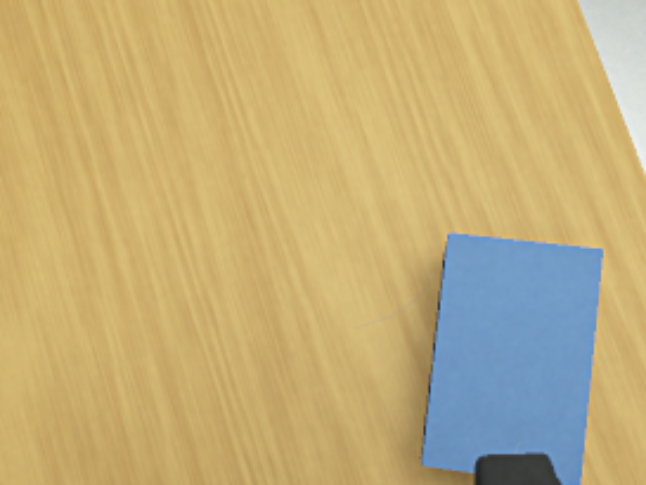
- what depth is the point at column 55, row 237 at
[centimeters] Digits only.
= 24.7
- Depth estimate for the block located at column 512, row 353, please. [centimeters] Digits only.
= 20.1
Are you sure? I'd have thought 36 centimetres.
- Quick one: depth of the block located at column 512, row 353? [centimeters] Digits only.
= 20.1
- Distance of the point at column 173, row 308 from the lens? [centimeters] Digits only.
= 24.1
